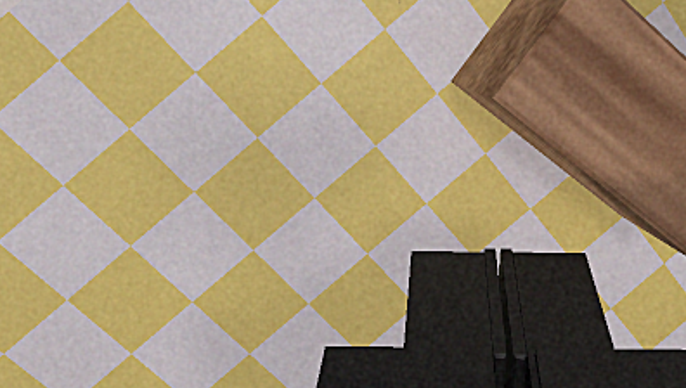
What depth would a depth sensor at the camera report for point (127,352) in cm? 18.8 centimeters
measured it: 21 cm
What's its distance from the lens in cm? 21 centimeters
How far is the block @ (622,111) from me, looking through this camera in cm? 14.5 centimeters
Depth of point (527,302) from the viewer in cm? 11.1 centimeters
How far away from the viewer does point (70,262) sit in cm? 20.2 centimeters
